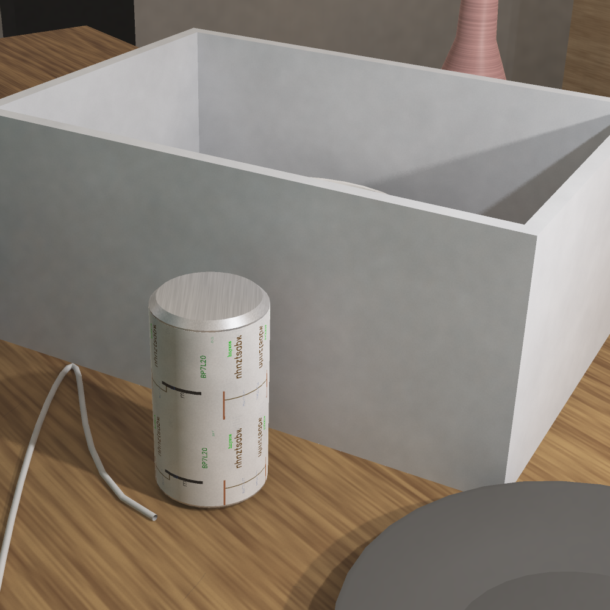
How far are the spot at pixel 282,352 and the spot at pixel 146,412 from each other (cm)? 10.6 centimeters
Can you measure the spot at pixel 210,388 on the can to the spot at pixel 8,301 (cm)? 24.9 centimeters
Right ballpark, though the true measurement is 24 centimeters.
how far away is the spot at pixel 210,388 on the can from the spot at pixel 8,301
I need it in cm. 24 centimeters
